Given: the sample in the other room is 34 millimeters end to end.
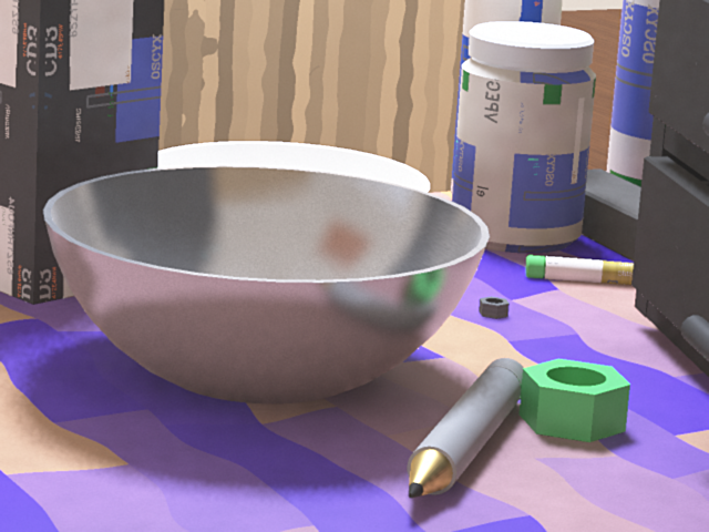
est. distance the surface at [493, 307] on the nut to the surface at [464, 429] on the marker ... 204 millimeters
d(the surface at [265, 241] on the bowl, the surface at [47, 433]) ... 187 millimeters
